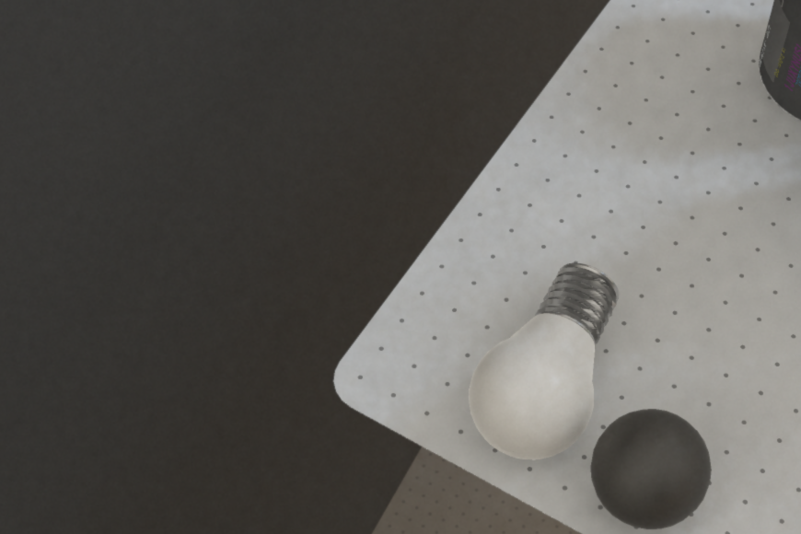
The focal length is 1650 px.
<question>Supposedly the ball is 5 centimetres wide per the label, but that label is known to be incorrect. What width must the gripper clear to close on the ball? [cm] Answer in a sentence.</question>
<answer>Measured across, the ball comes to 4.2 centimetres.</answer>
